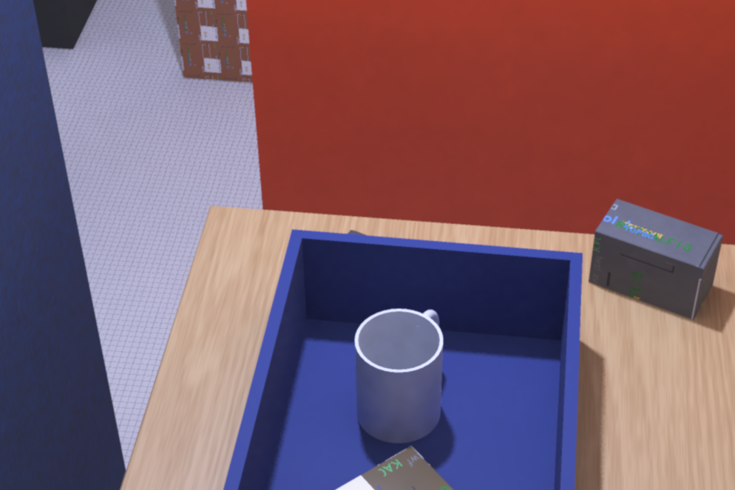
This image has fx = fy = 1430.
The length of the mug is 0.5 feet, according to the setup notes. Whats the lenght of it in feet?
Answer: 0.5 feet
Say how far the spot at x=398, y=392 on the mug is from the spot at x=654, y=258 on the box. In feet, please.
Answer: 1.3 feet
